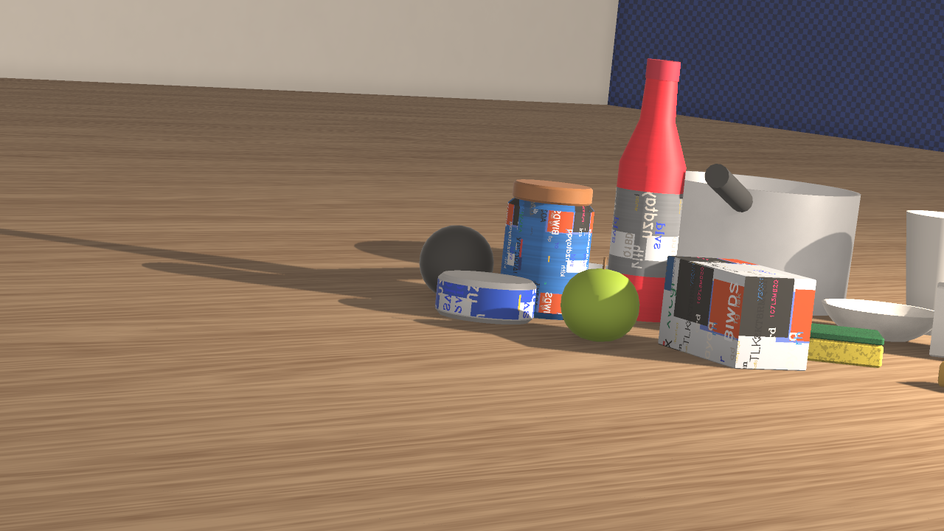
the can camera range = 2.49 metres.
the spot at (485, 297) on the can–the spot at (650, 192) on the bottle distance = 0.21 metres.
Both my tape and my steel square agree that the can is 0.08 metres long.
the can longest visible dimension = 0.08 metres.
